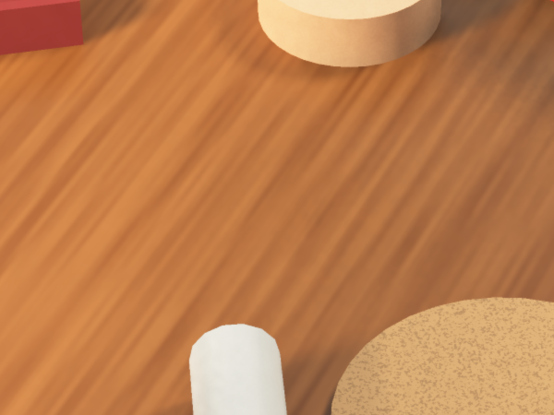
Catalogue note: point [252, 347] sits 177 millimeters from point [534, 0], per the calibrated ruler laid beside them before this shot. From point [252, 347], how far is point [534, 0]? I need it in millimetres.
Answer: 177 millimeters.
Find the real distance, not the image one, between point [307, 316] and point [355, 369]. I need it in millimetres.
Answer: 25 millimeters.
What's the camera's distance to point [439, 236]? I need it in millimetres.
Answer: 690 millimeters.
